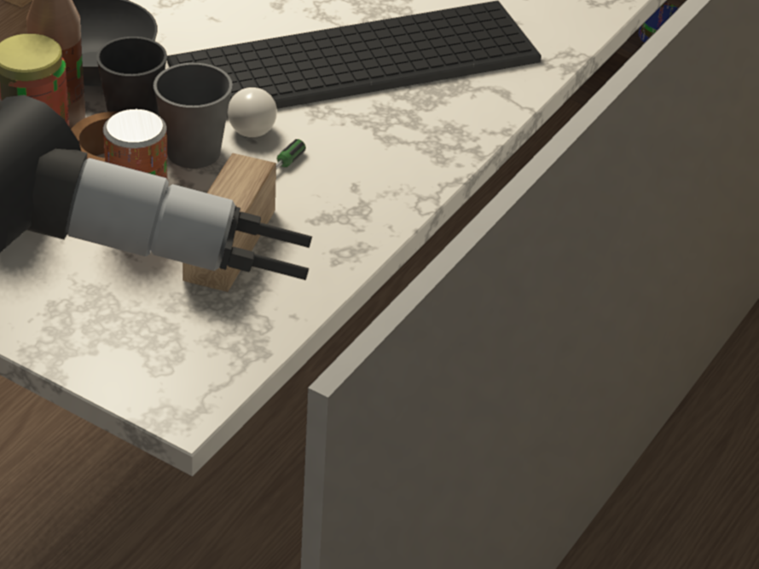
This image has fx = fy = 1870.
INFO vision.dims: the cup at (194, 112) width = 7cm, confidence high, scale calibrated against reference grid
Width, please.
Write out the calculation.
Real size = 7.0 cm (your figure)
Answer: 7.0 cm
